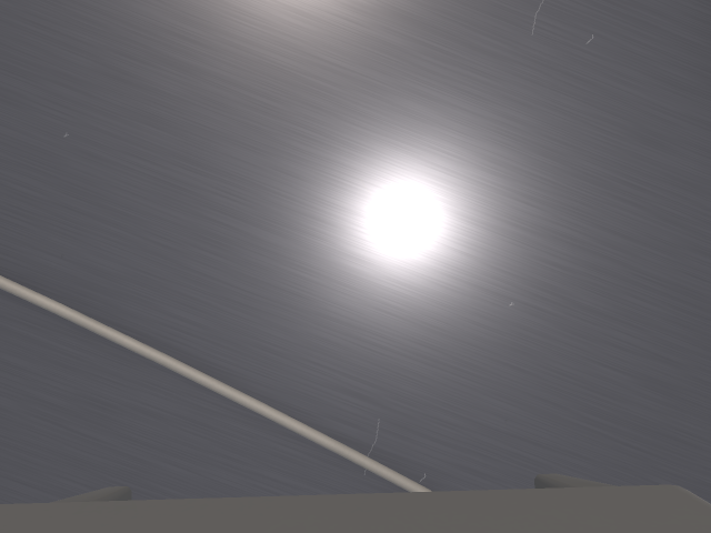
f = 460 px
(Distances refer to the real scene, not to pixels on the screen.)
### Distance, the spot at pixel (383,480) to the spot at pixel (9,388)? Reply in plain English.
Roughly 14 cm in a straight line.

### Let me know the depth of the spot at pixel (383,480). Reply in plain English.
I'd say 18 cm.

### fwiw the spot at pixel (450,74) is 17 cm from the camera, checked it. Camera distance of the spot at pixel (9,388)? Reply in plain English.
16 cm.

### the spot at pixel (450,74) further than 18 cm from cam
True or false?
false

